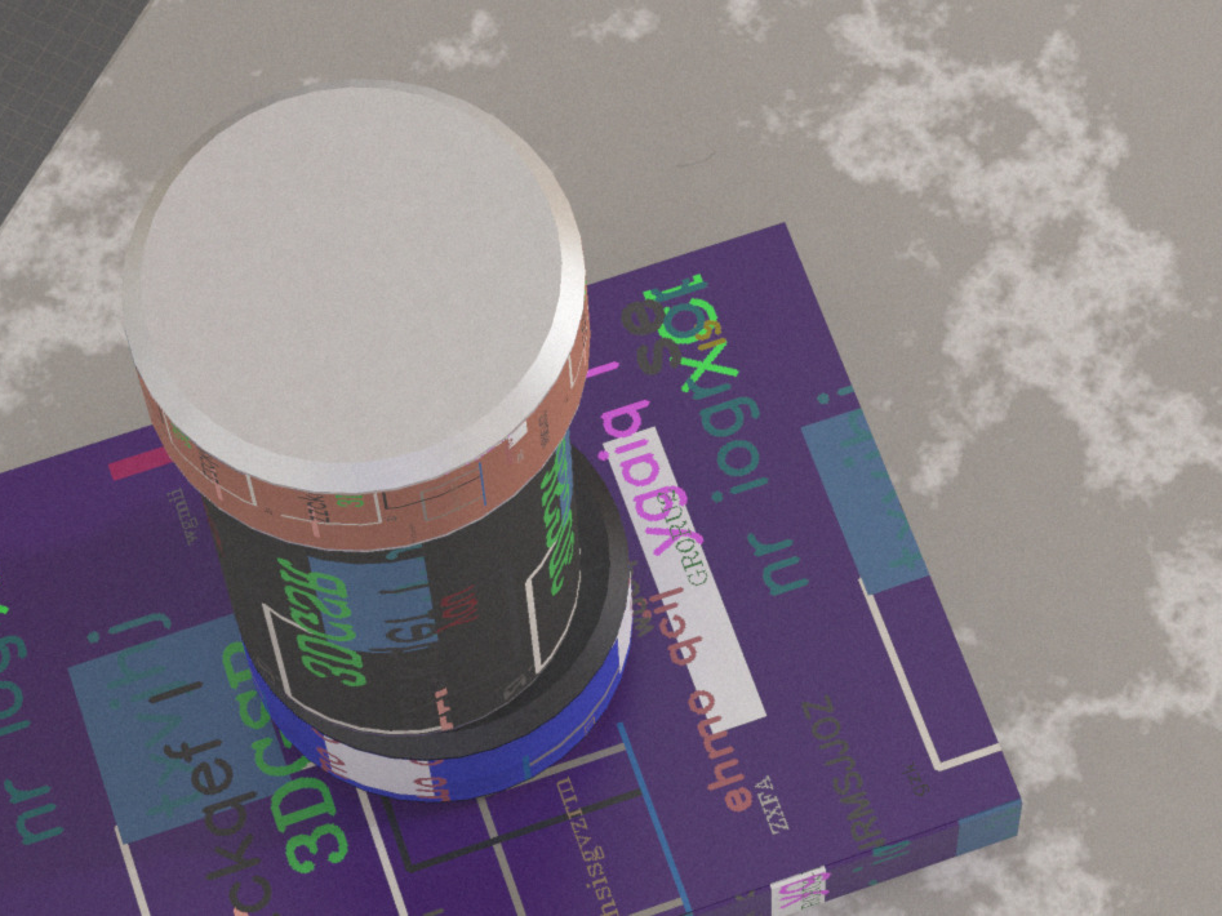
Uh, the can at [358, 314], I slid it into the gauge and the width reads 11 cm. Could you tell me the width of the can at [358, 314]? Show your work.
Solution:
True span = 11.0 cm (given)
So the width is 11.0 cm.
